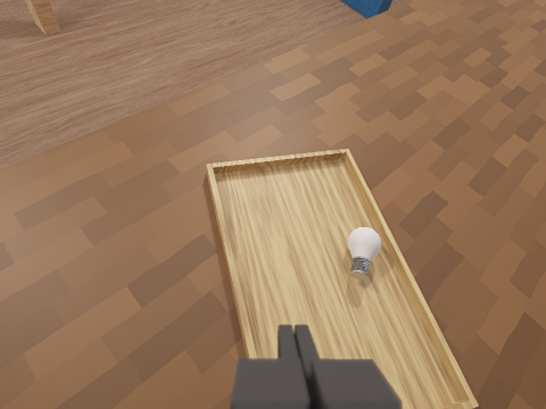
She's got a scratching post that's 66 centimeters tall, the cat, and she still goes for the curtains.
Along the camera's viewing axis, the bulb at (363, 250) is 26 centimeters out.
